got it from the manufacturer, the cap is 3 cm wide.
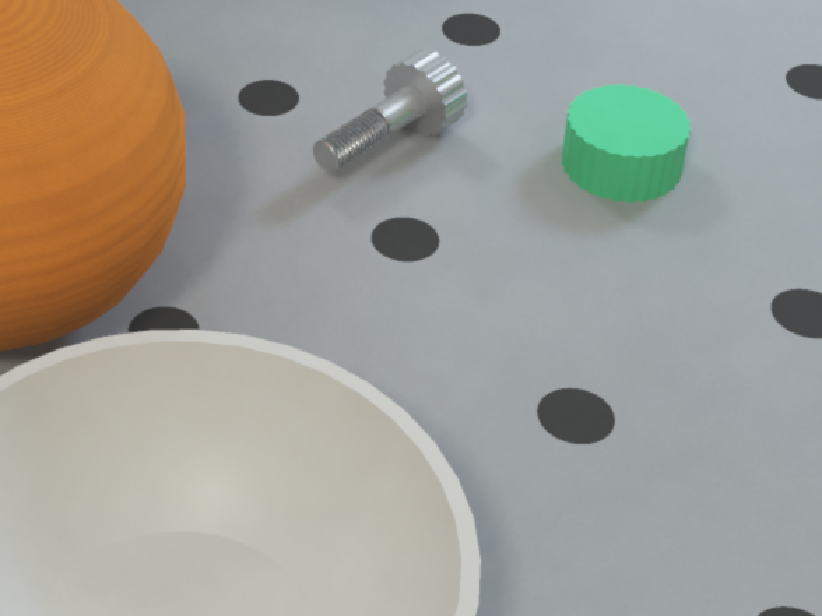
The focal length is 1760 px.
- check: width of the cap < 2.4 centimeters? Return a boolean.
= false
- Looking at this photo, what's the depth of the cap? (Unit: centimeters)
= 44.6
